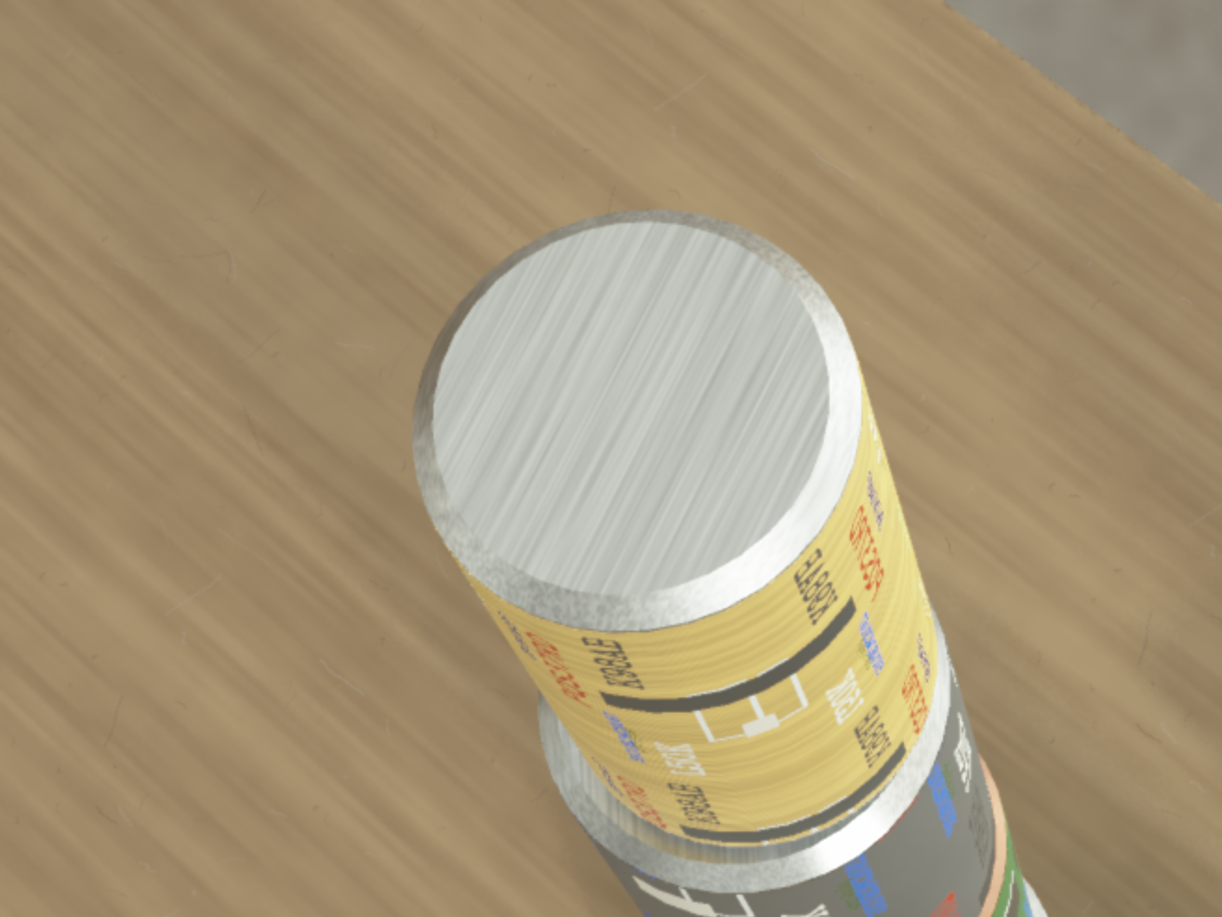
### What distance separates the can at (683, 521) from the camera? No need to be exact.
48 cm

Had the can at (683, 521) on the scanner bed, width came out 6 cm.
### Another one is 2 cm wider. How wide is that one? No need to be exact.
8 cm

